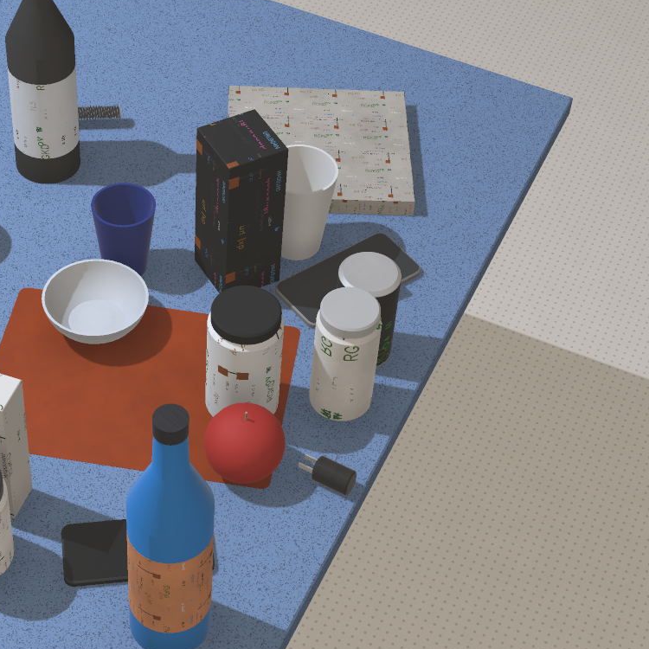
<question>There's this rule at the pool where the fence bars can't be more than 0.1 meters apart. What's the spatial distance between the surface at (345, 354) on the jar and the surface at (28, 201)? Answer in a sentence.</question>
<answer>From the surface at (345, 354) on the jar to the surface at (28, 201) it is 0.49 meters.</answer>
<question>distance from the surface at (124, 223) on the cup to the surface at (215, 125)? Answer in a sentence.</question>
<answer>In the real scene, the surface at (124, 223) on the cup and the surface at (215, 125) are separated by 0.19 meters, point to point.</answer>
